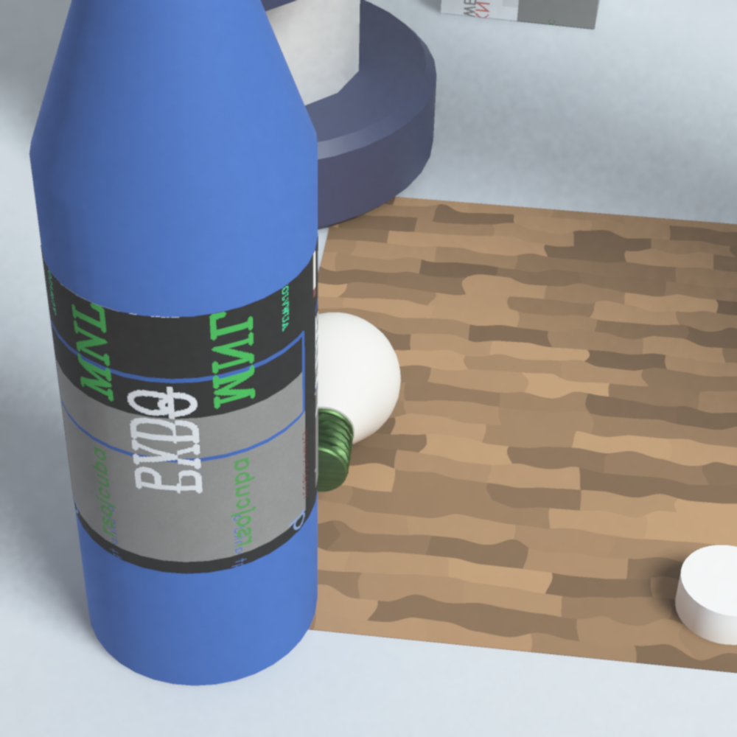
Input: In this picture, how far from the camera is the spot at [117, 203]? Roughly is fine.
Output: About 32 cm.
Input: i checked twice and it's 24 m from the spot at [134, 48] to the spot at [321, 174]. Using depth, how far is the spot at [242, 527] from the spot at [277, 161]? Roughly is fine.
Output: It's about 9 cm.
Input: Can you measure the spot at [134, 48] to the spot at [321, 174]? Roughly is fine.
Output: That 24 m doesn't fit this picture. I'd estimate 24 cm.
